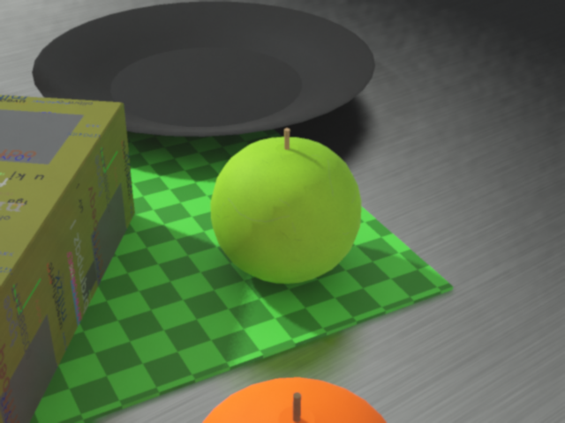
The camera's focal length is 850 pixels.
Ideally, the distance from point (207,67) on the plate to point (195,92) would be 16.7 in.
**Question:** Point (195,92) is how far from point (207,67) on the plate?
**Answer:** 1.8 in

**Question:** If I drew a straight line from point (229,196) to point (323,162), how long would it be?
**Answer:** 1.9 in

